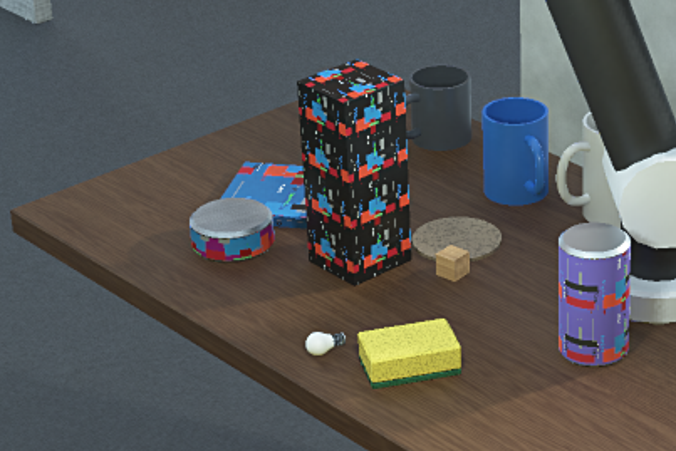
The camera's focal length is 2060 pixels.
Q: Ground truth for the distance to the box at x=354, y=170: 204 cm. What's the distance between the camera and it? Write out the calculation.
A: Distance from the camera = 204.0 cm (from the question)
So the depth is 204.0 cm.
